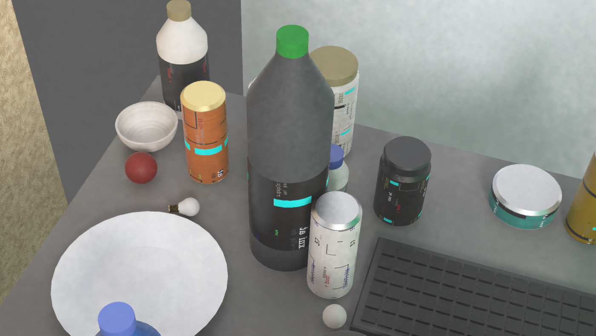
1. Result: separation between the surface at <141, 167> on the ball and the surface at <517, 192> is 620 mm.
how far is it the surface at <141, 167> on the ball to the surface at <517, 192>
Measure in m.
0.62 m
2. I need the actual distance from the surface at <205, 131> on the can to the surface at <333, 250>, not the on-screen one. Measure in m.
roughly 0.301 m
